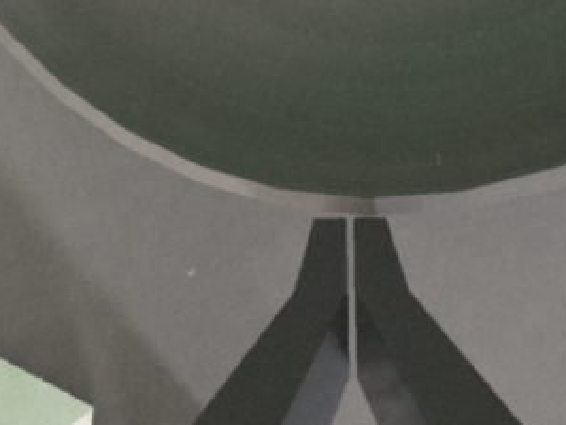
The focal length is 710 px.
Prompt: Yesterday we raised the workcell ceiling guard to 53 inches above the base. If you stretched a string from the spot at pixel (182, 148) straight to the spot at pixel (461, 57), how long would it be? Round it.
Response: 2 inches

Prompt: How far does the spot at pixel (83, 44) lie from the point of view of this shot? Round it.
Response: 5 inches

